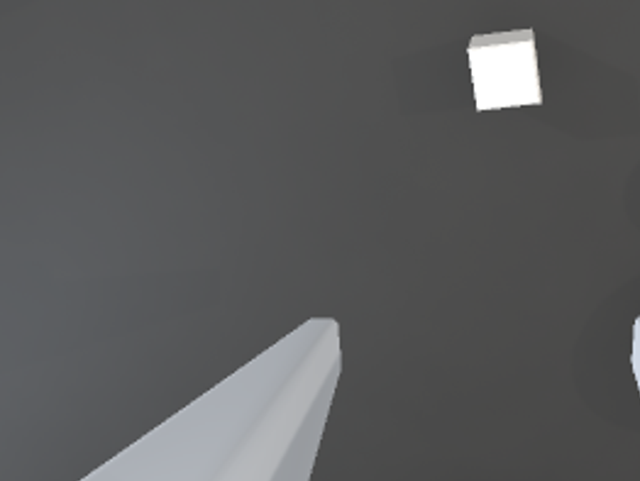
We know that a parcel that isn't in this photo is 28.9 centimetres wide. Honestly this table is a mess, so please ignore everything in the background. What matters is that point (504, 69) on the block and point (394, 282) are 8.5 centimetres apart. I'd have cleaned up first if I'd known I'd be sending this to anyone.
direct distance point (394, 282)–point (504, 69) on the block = 8.5 centimetres
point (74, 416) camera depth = 31.2 centimetres
